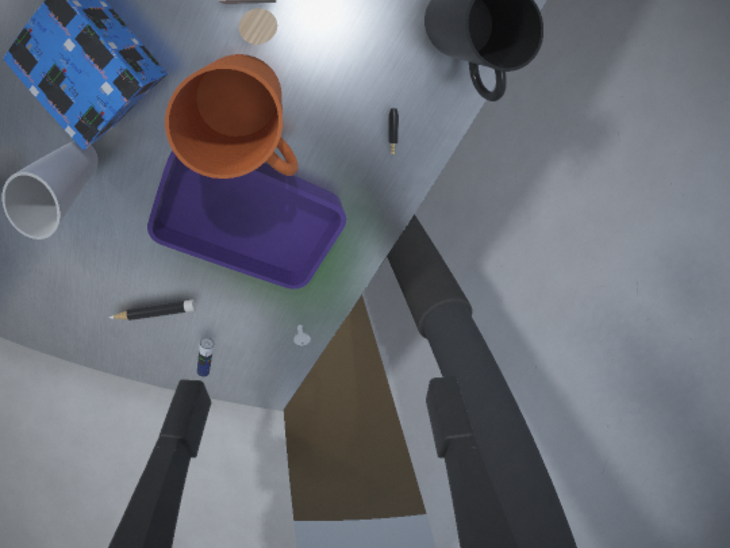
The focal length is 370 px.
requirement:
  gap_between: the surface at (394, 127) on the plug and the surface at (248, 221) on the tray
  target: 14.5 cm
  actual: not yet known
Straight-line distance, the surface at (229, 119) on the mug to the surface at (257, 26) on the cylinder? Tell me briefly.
Somewhere around 10.3 cm.
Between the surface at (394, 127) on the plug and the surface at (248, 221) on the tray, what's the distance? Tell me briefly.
Roughly 19 cm.
